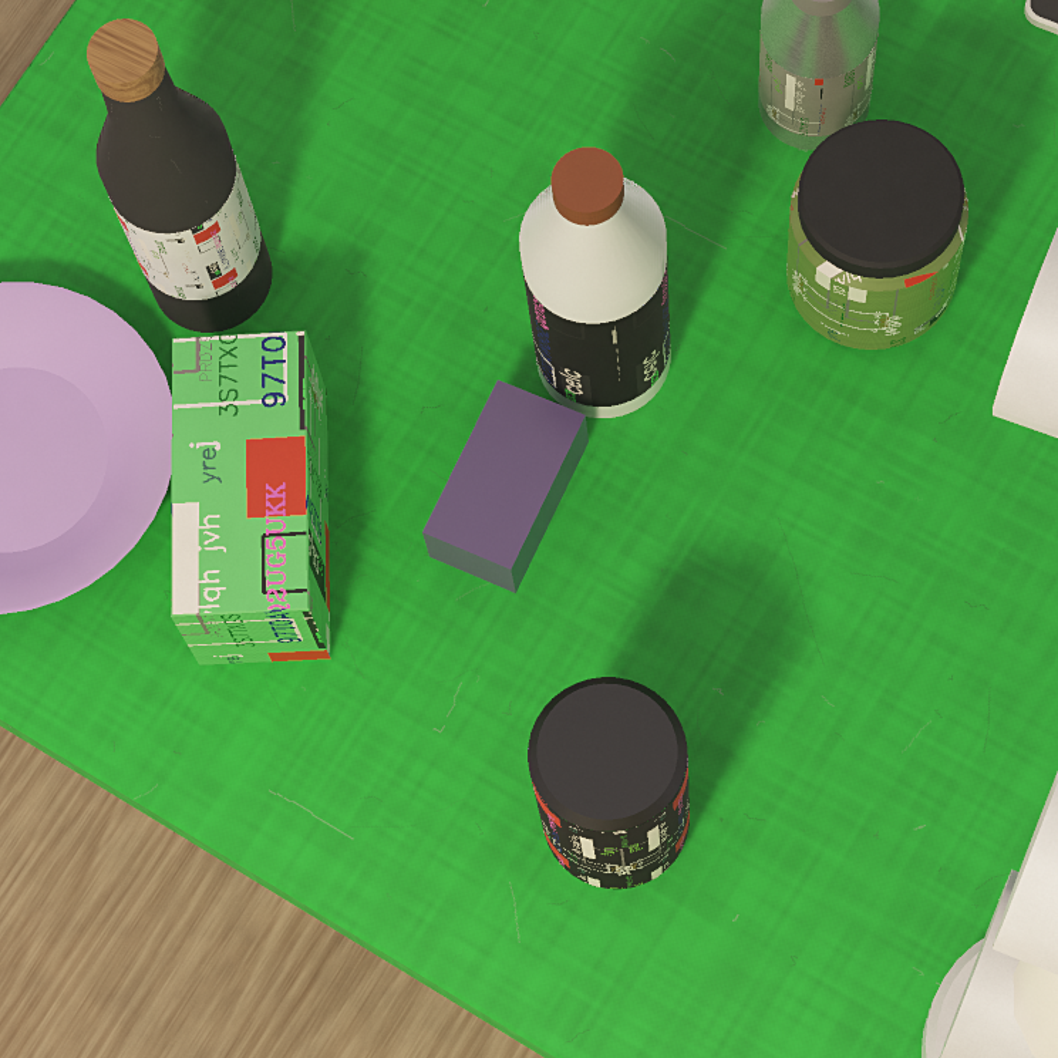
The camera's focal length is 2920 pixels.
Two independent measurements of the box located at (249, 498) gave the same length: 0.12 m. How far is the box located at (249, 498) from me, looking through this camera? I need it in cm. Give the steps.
True size ≈ 12.0 cm, as given
Edges: (246, 334), (251, 662)
Apparent size = sqrt((251 - 246)^2 + (662 - 334)^2) = 328 px
Depth = focal length * true size / apparent size = 2920 * 12.0 / 328 = 106.8 cm
